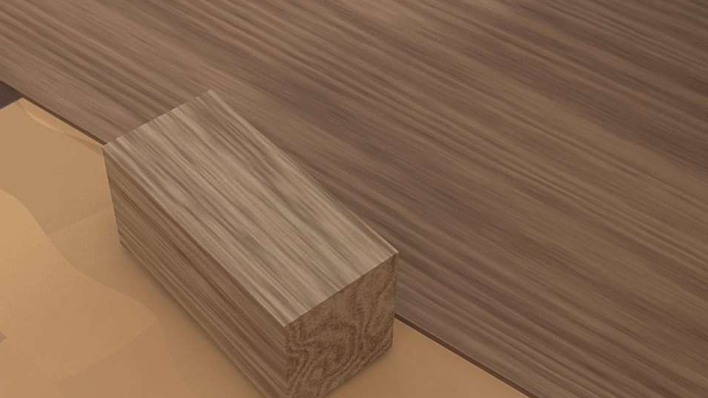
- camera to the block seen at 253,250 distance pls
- 26.9 cm
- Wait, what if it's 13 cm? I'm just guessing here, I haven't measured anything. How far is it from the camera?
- 26.9 cm
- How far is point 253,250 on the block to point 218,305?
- 2 cm
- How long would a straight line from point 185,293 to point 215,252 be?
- 3.2 cm
